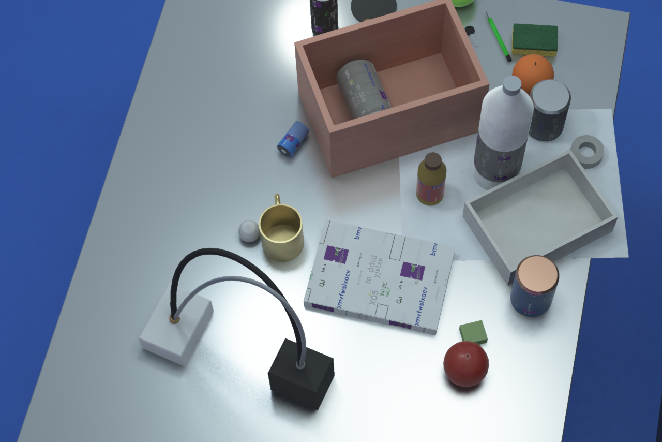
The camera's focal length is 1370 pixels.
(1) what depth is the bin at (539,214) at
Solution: 2.5 meters.
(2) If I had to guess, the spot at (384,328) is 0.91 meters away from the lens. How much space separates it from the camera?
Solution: 2.41 meters.
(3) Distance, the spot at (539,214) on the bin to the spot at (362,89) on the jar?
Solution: 0.4 meters.
